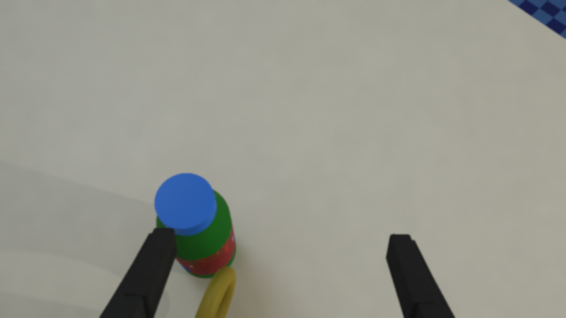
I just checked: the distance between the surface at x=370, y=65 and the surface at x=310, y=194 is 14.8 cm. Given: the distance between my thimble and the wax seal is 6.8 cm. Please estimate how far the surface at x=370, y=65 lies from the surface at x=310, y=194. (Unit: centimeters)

14.8 cm

